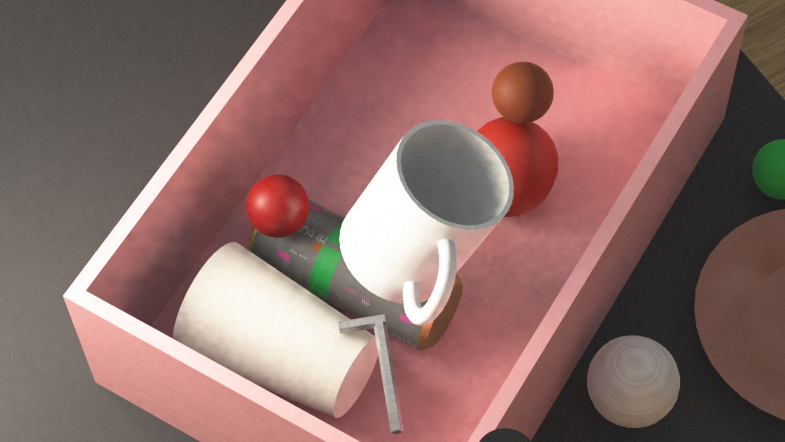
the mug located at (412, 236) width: 7.3 cm
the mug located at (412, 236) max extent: 11.6 cm
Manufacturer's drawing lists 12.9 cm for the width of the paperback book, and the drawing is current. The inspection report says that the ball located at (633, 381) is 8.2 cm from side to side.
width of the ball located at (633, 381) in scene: 8.2 cm
